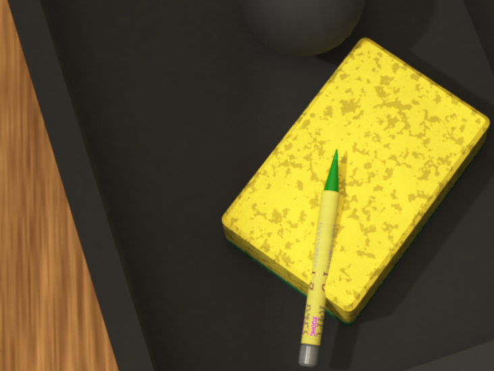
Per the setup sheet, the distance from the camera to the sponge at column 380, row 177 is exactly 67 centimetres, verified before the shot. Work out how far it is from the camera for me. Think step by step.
Depth = 67.0 cm (given)
So the depth is 67.0 cm.
